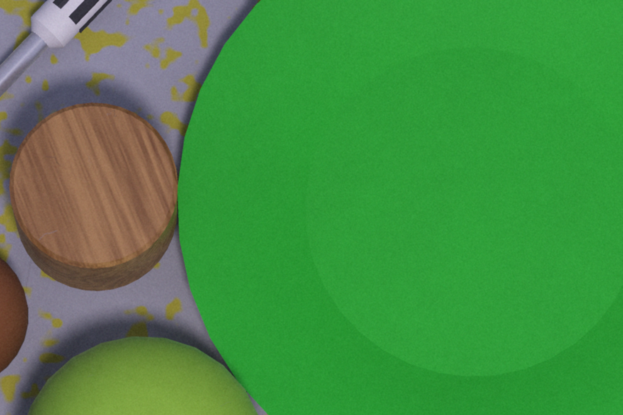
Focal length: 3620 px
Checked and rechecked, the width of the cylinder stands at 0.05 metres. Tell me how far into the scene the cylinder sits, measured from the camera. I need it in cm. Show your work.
Real size = 5.0 cm (as stated)
Edge pixels: (10, 196), (177, 196)
Apparent size = 177 - 10 = 167 px
Distance = focal length * real size / apparent size = 3620 * 5.0 / 167 = 108.4 cm
